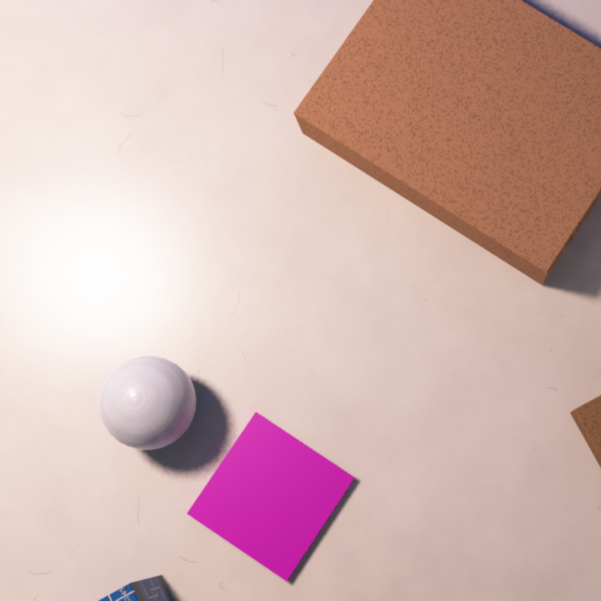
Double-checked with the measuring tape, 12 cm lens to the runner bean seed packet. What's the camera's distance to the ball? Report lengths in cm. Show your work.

Real size ≈ 5.6 cm
Edge pixels: (113, 437), (181, 368)
Size in pixels = √((181 − 113)² + (437 − 368)²) = 97 px
Focal length ≈ 1100 px
Distance from the camera = focal length × real size ÷ size in pixels = 1100 × 5.6 ÷ 97 = 63.5 cm
